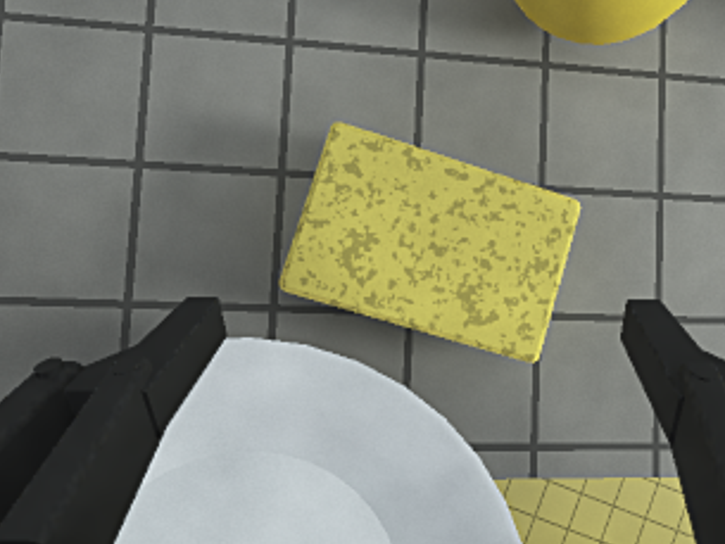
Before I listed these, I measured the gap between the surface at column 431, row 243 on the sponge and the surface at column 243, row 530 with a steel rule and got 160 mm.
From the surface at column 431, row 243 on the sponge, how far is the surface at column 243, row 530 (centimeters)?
16 centimetres

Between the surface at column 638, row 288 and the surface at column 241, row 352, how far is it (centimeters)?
approx. 19.8 centimetres

